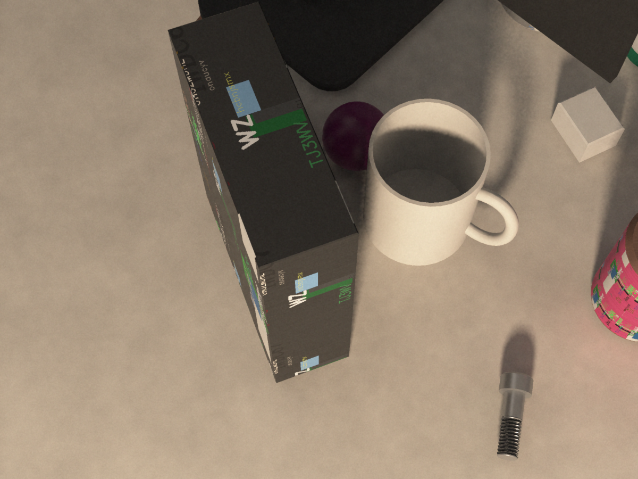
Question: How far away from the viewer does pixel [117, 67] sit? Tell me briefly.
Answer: Around 90.8cm.

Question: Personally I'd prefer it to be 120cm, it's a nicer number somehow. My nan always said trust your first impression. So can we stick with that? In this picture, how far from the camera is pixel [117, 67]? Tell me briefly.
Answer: 90.8cm or so.

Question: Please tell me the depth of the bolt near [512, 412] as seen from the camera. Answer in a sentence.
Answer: I'd say 76.6cm.

